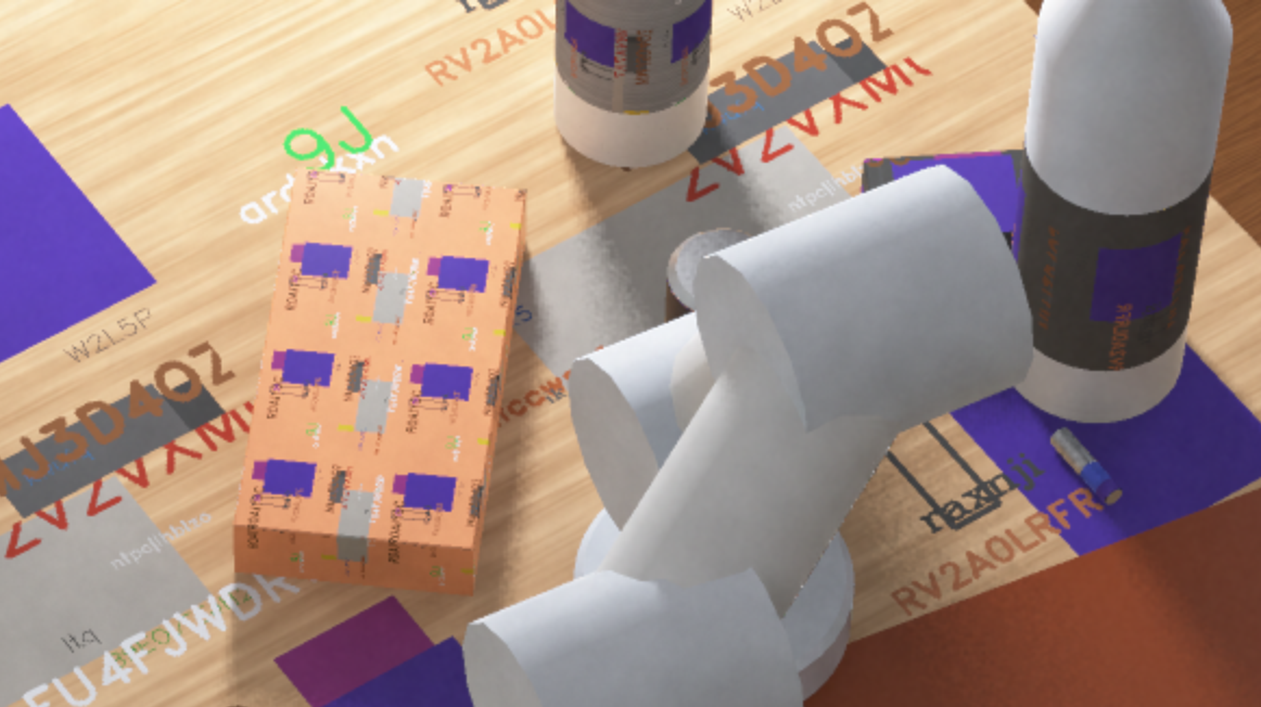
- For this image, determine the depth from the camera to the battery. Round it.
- 3.1 m
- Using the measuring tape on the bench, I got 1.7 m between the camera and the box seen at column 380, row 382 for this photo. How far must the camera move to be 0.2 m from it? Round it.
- 1.5 m
